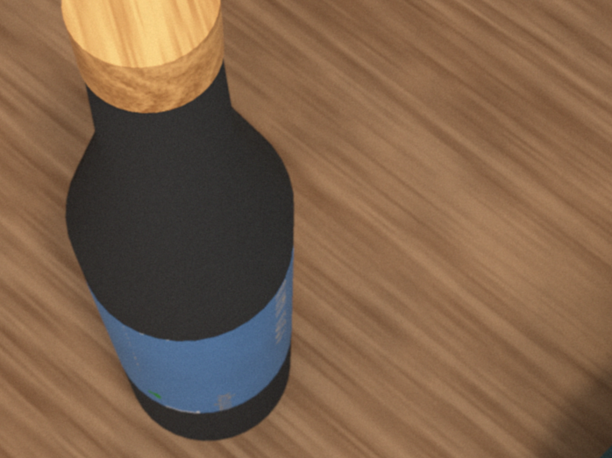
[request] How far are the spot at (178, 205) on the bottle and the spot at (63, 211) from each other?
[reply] Straight line: 0.201 metres.
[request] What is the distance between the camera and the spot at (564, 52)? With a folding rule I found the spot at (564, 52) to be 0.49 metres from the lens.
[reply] You said it's 0.49 metres.
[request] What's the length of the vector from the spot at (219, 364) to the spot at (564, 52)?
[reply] It comes to 0.231 metres.
